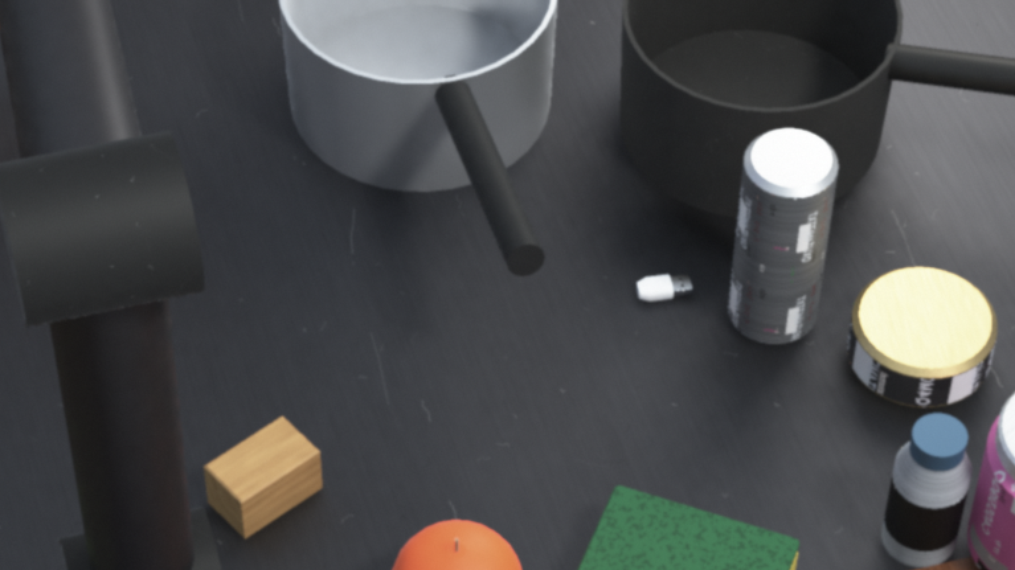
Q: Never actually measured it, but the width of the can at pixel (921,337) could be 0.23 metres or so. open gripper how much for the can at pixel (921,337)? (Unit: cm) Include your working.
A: Depth: about 167.4 cm
Edge pixels: (851, 321), (992, 352)
Size in the image = sqrt((992 - 851)^2 + (352 - 321)^2) = 144 px
Focal length: about 2890 px
Real size = depth * size in the image / focal length = 167.4 * 144 / 2890 = 8.3 cm
